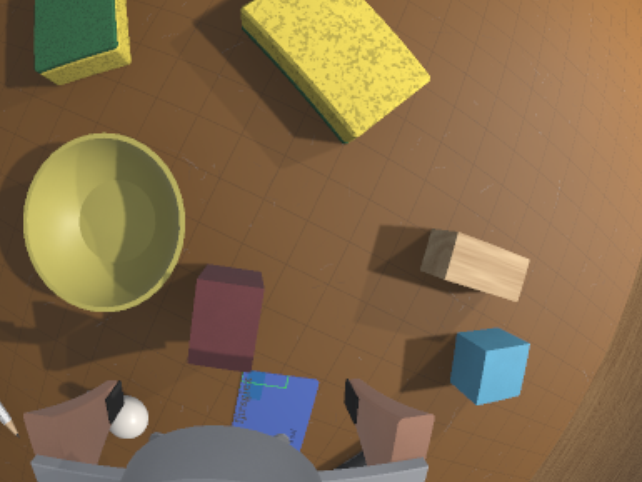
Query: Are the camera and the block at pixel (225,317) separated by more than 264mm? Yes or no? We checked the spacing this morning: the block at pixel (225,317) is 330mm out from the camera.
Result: Yes.
